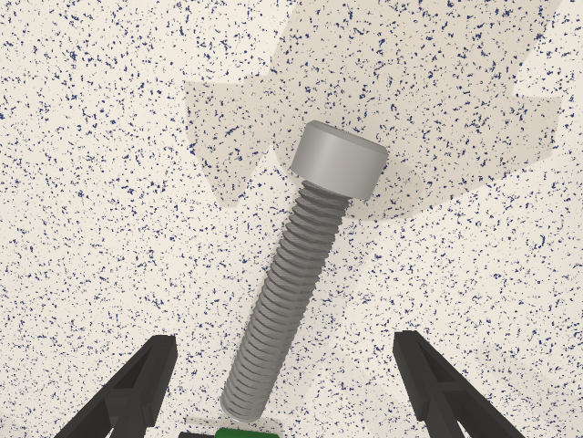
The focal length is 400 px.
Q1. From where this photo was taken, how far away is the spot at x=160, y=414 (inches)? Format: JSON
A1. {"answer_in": 7.8}

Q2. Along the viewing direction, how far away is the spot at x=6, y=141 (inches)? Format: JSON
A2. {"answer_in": 6.6}

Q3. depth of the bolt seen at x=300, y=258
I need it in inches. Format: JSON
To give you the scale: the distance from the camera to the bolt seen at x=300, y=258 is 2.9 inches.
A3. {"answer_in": 2.9}

